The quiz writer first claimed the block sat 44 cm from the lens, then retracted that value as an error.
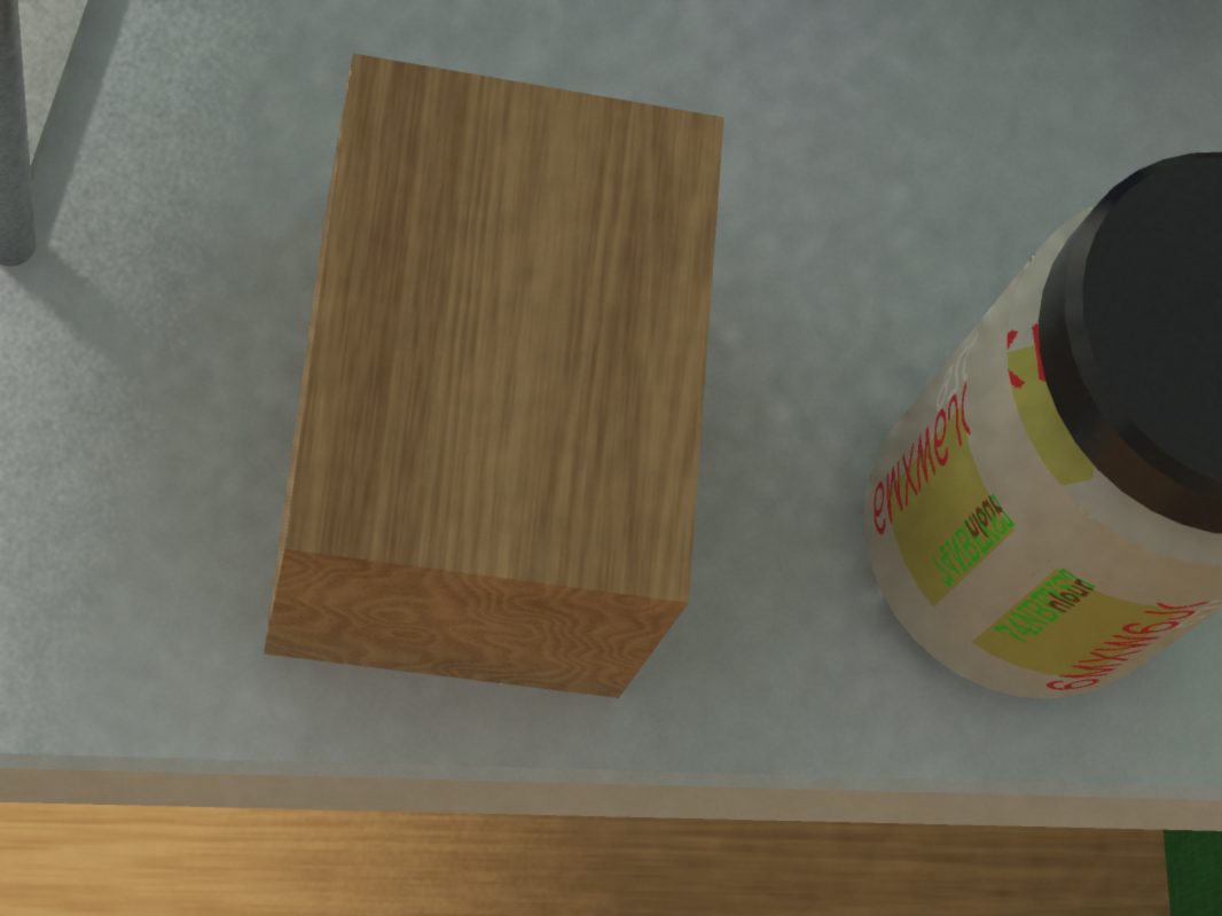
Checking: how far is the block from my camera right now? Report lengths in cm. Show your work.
Real span ≈ 6.2 cm
Opposite edges: (305, 353), (701, 408)
Span in pixels = √((701 - 305)² + (408 - 353)²) = 400 px
Focal length ≈ 2440 px
Distance from the camera = focal length × real span / span in pixels = 2440 × 6.2 / 400 = 37.8 cm
